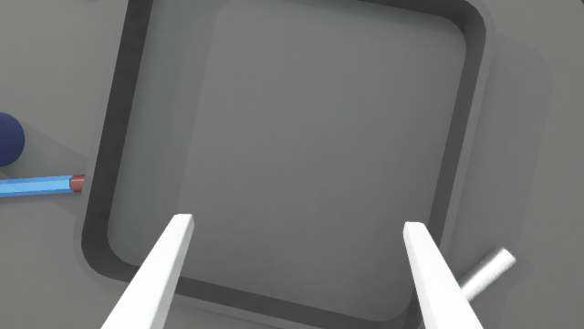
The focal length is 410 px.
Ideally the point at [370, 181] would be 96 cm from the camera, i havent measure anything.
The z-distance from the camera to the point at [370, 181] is 21 cm.
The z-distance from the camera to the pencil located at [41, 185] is 22 cm.
